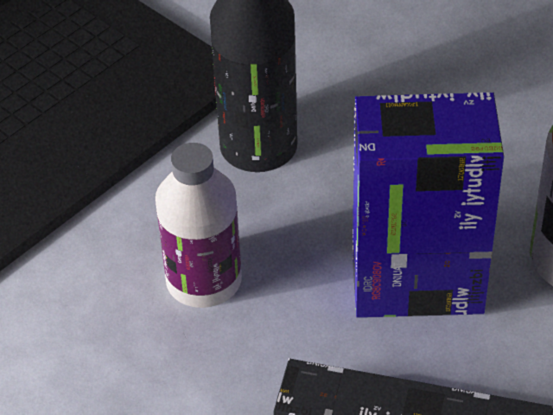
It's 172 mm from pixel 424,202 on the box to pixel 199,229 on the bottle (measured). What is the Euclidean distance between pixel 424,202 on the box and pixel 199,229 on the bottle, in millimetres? 172
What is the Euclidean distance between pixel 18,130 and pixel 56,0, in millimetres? 173
